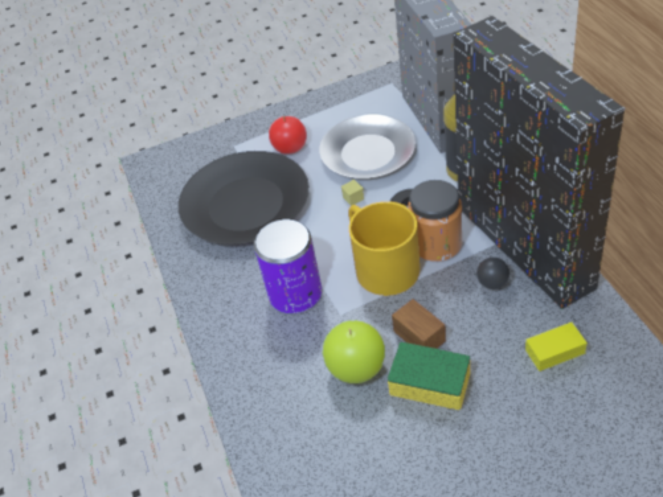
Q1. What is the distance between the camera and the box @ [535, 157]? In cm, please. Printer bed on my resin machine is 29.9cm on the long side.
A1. 98.1cm

